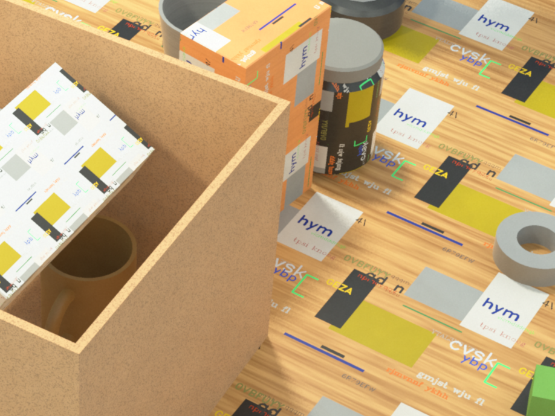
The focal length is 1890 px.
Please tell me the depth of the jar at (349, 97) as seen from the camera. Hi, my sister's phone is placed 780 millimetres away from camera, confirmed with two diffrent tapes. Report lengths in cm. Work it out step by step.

Actual span ≈ 11.9 cm
Endpoints: (343, 172), (359, 22)
Span in pixels = √((359 - 343)² + (172 - 22)²) = 151 px
Distance from the camera = focal length · actual span / span in pixels = 1890 · 11.9 / 151 = 148.9 cm
